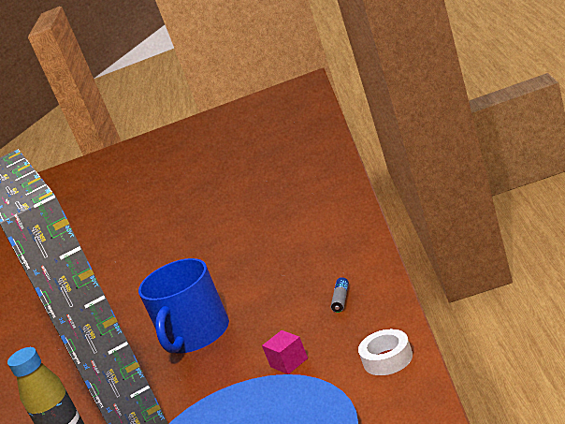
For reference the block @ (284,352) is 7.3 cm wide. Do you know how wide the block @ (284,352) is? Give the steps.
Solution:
True span = 7.3 cm (from the question)
No estimate is needed, so the answer is 7.3 cm.
